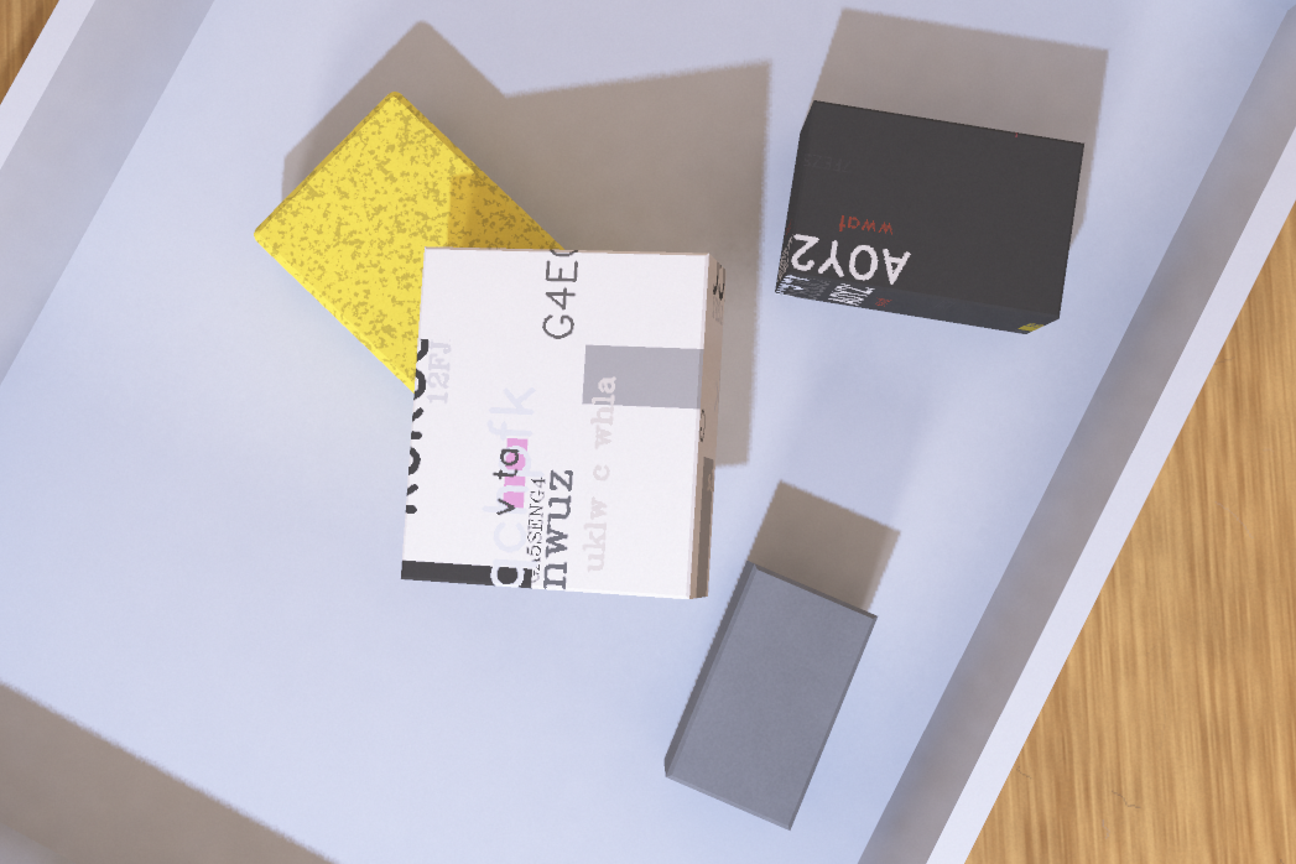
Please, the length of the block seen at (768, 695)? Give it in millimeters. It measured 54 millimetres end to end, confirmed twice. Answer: 54
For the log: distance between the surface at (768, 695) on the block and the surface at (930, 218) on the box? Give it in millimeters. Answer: 119
